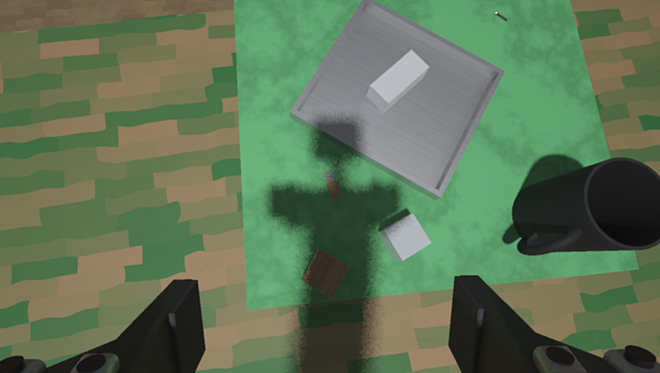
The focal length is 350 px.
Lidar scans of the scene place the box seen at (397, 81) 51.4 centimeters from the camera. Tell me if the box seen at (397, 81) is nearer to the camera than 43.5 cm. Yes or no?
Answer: No.
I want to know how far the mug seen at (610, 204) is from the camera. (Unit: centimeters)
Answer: 47.2
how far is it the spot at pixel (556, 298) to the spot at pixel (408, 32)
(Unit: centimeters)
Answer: 46.4
